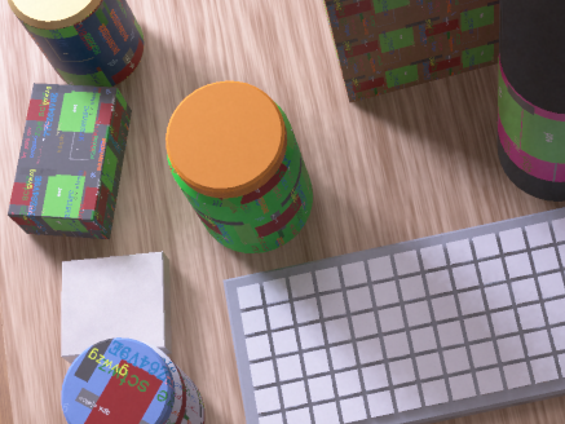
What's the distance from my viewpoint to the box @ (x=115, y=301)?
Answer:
92.5 centimetres
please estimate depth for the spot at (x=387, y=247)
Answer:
91.5 centimetres
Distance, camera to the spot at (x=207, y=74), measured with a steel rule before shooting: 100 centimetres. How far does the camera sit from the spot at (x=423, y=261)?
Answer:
90.6 centimetres
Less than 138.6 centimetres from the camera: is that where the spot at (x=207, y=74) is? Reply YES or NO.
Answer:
YES
